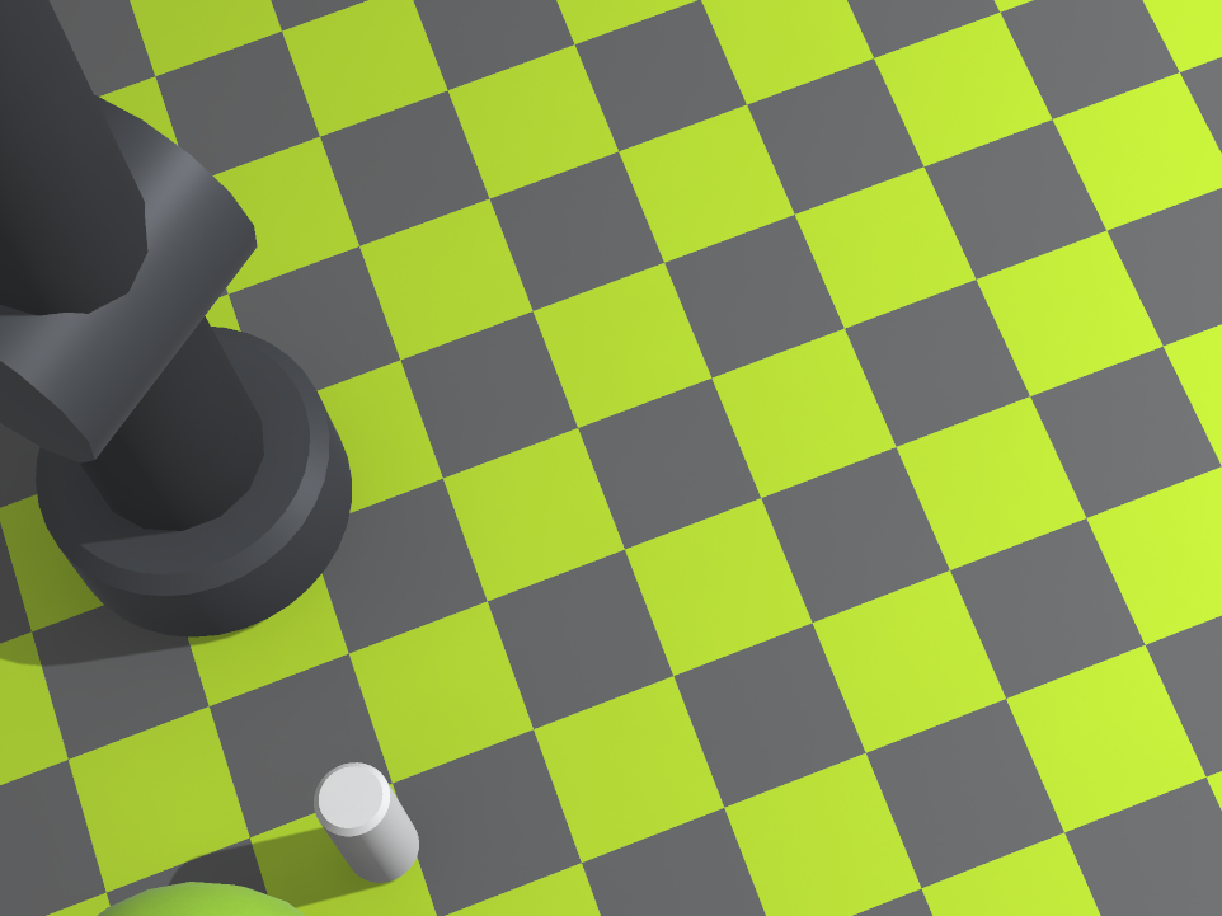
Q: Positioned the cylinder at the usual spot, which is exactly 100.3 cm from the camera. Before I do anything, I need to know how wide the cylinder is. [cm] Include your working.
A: Depth = 100.3 cm (as stated)
Endpoints: (335, 843), (398, 801)
Size in pixels = √((398 - 335)² + (843 - 801)²) = 76 px
Focal length ≈ 3160 px
True size = depth · size in pixels / focal length = 100.3 · 76 / 3160 = 2.4 cm
